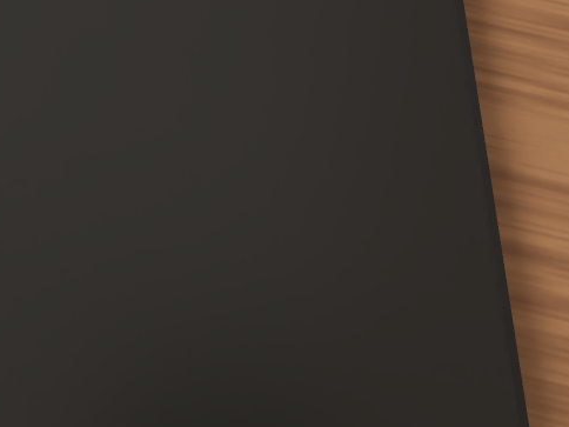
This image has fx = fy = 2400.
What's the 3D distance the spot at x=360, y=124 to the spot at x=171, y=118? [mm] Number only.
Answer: 27
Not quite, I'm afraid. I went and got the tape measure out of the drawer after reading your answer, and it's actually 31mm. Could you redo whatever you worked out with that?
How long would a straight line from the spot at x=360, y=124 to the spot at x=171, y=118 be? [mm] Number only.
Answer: 31
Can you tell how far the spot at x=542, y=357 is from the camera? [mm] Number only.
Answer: 375
